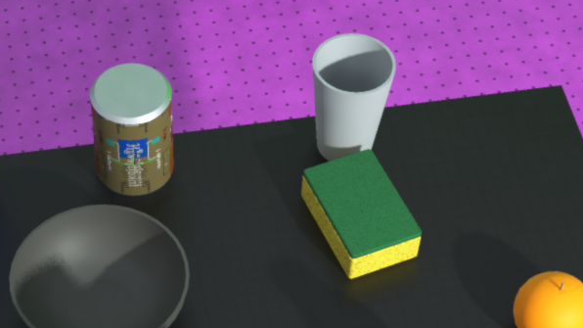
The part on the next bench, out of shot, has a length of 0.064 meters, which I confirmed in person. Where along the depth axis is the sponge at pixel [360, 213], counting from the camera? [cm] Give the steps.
Real size ≈ 11.4 cm
Opposite edges: (331, 161), (390, 264)
Size in pixels = √((390 − 331)² + (264 − 161)²) = 119 px
Focal length ≈ 1490 px
Depth = focal length × real size / size in pixels = 1490 × 11.4 / 119 = 142.7 cm
